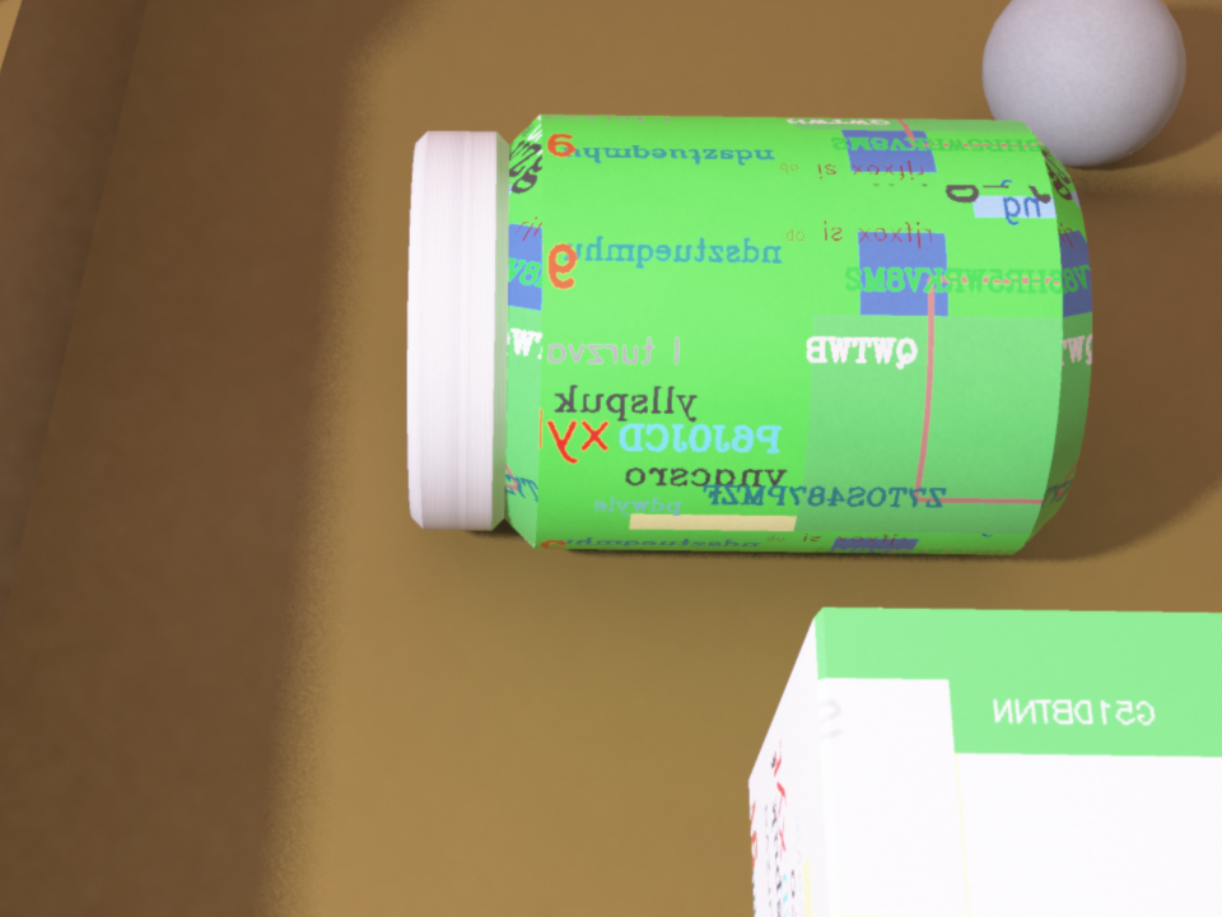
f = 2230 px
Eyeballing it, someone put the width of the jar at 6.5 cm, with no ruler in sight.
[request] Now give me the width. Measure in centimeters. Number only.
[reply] 6.8
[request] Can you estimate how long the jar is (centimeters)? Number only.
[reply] 10.2
